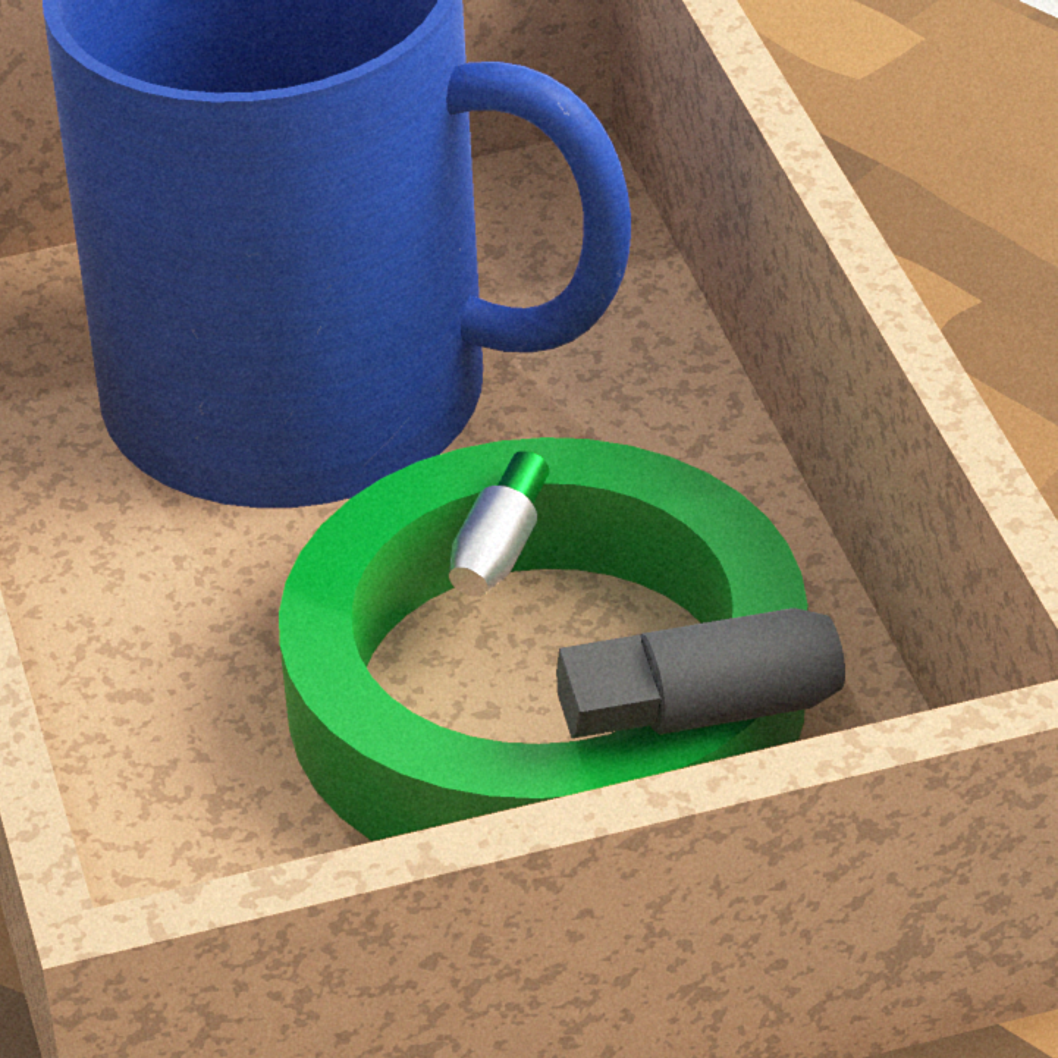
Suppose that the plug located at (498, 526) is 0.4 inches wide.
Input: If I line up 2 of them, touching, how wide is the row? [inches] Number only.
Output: 0.8
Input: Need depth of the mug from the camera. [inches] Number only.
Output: 24.7
